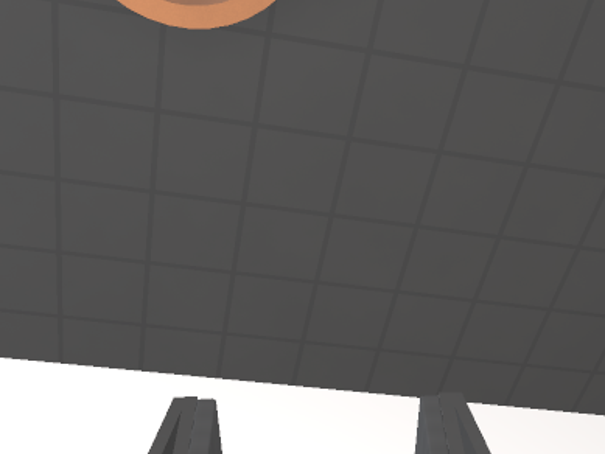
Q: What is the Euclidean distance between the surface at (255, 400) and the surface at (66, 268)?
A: 36.3 centimeters
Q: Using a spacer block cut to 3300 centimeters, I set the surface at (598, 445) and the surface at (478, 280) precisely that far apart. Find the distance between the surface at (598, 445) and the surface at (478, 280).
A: About 43.6 centimeters, going by the photo. Is 3300 centimeters a typo?
